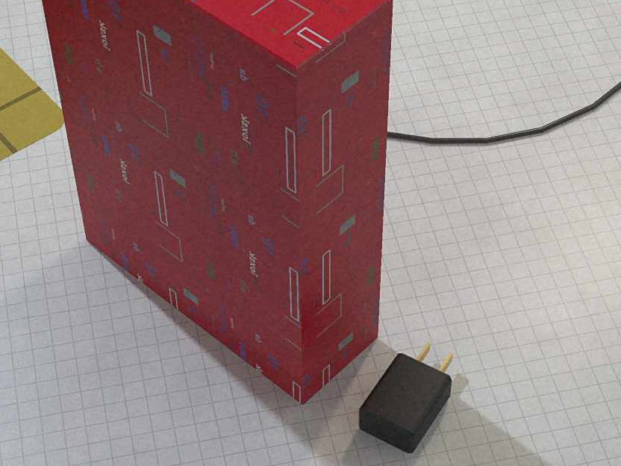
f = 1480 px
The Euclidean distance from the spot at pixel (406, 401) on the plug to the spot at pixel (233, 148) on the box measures 16.2 cm.
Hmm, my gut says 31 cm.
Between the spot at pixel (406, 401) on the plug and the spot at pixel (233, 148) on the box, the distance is 16.2 cm.
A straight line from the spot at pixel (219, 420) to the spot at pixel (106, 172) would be 13.5 cm long.
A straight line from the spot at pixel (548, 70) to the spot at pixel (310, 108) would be 34 cm long.
